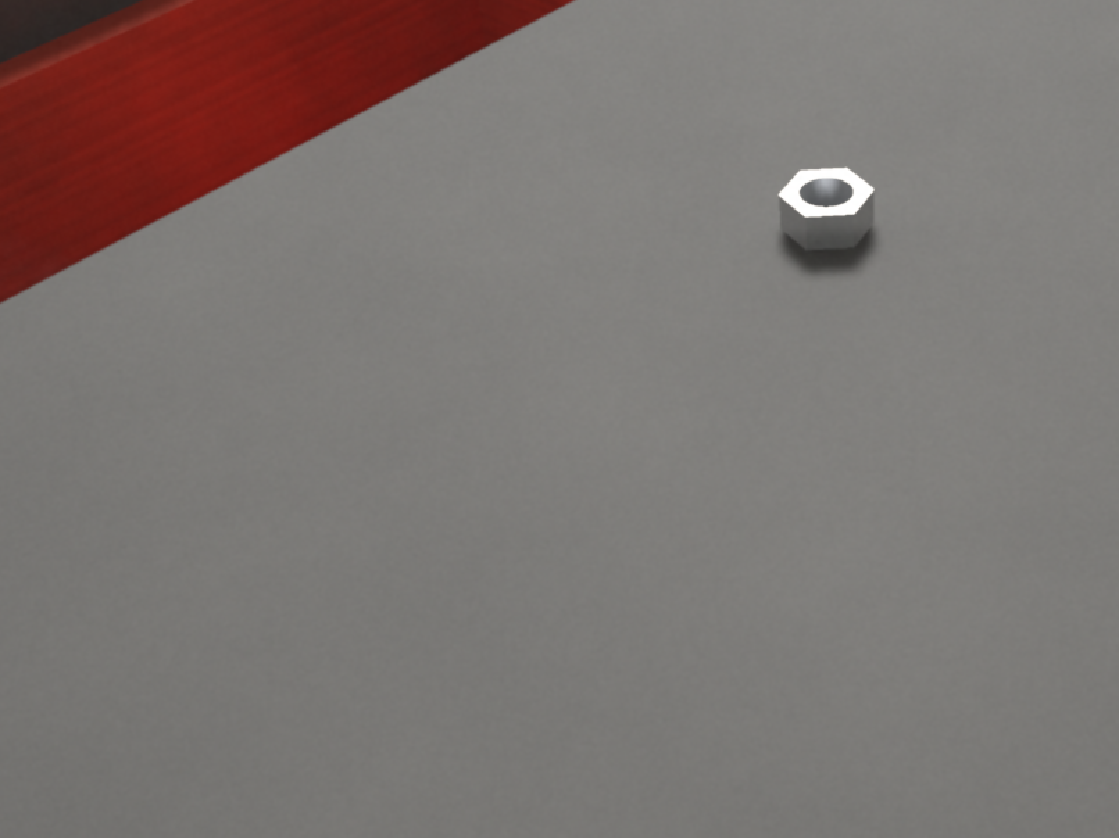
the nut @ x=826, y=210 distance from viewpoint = 23.4 centimeters
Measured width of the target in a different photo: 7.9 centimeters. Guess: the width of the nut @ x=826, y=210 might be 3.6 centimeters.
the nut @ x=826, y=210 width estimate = 1.1 centimeters
